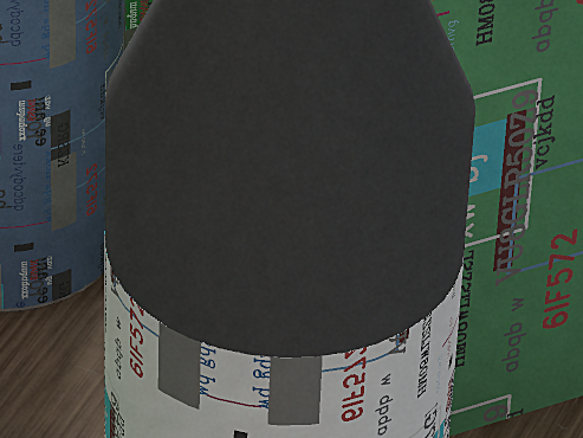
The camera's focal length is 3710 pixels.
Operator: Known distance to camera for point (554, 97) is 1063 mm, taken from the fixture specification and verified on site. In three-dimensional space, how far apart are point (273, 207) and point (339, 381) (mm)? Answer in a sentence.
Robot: In the real scene, point (273, 207) and point (339, 381) are separated by 57 mm, point to point.
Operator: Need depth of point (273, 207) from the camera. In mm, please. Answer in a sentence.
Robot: The depth at point (273, 207) is 866 mm.
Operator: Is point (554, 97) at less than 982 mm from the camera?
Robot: Nope
